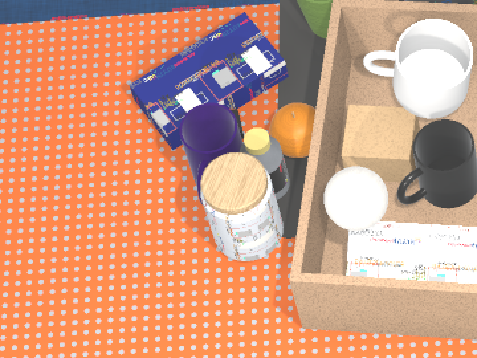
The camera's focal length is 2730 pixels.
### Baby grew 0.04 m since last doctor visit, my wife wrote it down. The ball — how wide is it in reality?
0.07 m

